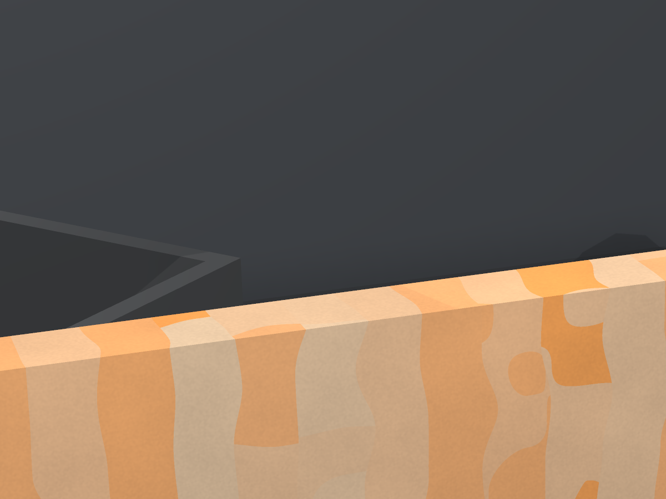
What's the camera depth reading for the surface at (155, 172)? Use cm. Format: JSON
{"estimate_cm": 163.1}

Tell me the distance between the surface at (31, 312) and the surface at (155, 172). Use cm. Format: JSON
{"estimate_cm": 46.1}

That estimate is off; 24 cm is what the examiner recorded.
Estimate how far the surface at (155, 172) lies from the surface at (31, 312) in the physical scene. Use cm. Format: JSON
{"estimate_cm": 24}

